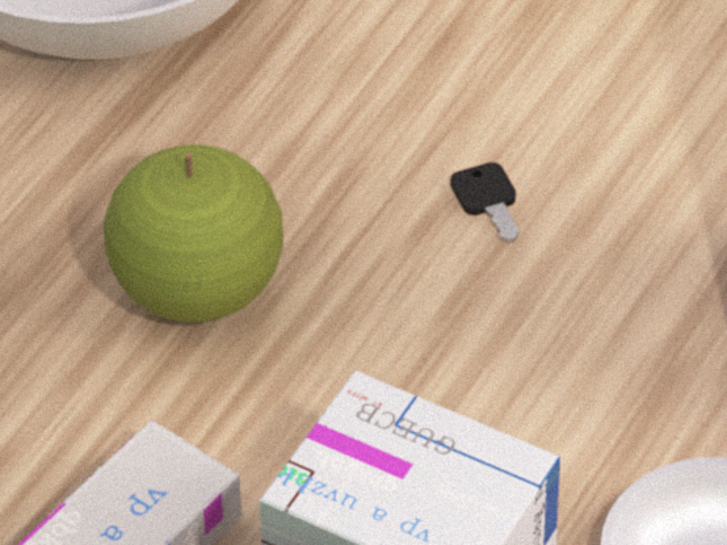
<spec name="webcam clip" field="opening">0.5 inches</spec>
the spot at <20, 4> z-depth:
52.5 inches
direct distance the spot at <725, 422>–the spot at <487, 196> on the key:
5.4 inches
